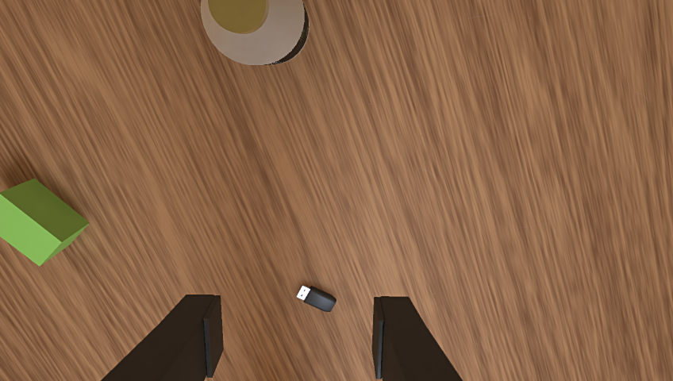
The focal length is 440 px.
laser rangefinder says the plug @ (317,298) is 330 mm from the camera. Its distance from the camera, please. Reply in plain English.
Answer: In camera coordinates, the plug @ (317,298) has a depth of 330 mm.
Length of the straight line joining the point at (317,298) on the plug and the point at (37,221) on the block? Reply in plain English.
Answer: The straight-line distance between the point at (317,298) on the plug and the point at (37,221) on the block is 192 mm.
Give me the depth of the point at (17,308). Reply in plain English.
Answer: Relative to the camera, the point at (17,308) sits at a depth of 334 mm.
